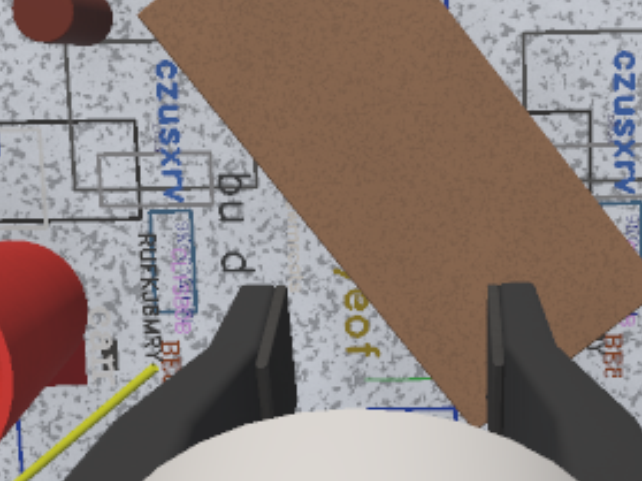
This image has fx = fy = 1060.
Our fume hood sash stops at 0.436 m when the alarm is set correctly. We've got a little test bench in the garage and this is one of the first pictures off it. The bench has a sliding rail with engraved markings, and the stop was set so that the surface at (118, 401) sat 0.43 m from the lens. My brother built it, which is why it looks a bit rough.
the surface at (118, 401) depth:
0.43 m
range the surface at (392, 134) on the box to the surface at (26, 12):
0.13 m
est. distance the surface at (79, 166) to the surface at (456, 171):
0.147 m
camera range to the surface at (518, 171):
0.371 m
